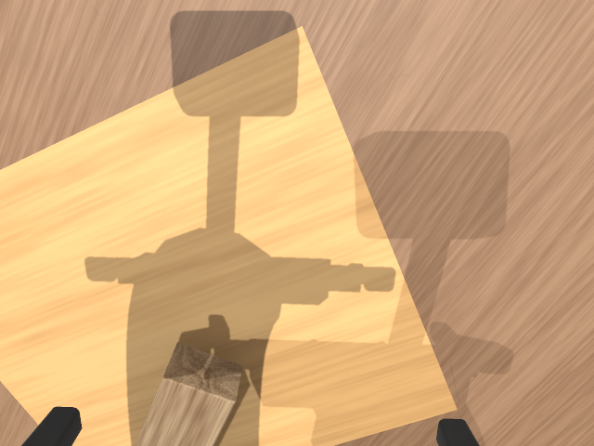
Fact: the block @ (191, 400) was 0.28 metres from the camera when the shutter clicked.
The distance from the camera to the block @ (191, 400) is 0.28 metres.
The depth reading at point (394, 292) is 0.285 metres.
